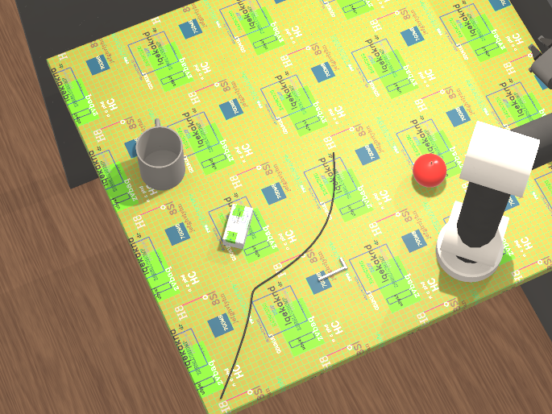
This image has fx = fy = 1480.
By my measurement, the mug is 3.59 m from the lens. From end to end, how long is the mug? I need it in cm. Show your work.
Depth = 359.0 cm (your figure)
Opposite edges: (155, 118), (164, 189)
Size in pixels = sqrt((164 - 155)**2 + (189 - 118)**2) = 72 px
Actual size = depth * size in pixels / focal length = 359.0 * 72 / 1480 = 17.5 cm
